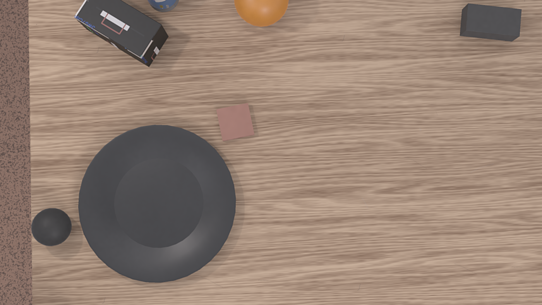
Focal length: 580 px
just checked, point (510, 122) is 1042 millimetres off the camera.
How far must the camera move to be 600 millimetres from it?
442 millimetres
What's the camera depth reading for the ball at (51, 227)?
959 millimetres
